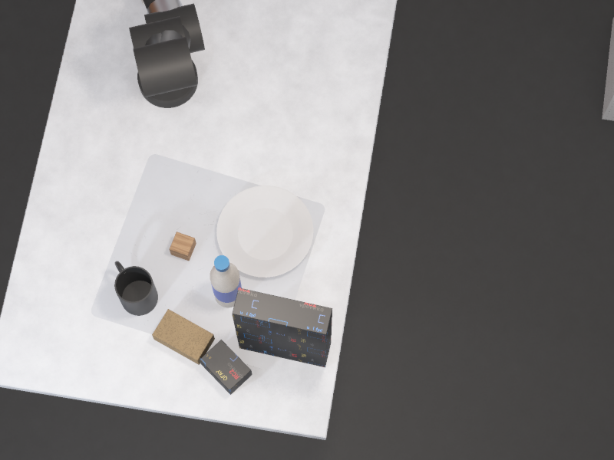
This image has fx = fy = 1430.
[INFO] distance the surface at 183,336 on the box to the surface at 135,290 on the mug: 0.5 feet
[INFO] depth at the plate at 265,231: 10.1 feet
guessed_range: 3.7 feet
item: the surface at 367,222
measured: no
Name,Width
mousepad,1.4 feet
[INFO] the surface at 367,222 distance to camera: 12.2 feet
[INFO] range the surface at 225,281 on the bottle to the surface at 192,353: 0.6 feet
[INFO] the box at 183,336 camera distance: 9.7 feet
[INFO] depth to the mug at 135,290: 9.9 feet
